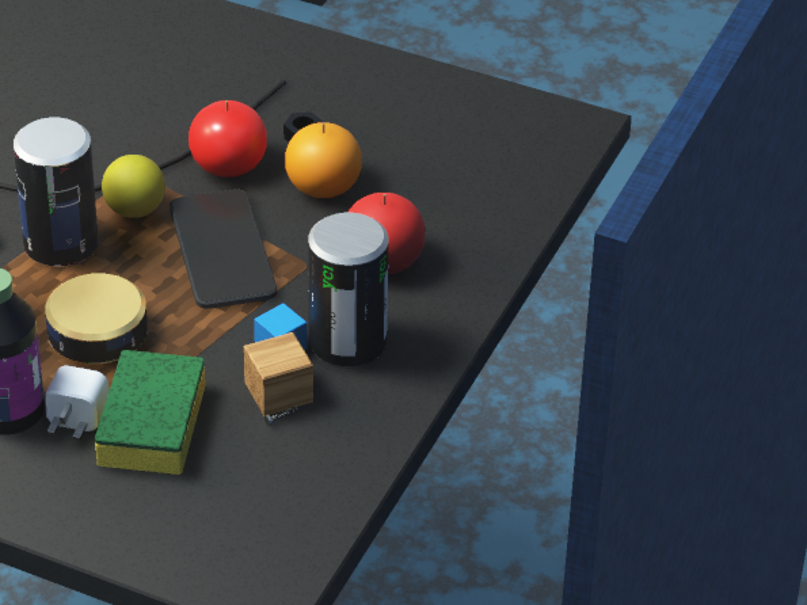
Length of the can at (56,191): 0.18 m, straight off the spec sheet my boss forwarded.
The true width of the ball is 0.07 m.
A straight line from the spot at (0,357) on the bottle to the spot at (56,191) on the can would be 0.28 m long.
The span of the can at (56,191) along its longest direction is 0.18 m.
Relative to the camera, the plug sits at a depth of 2.79 m.
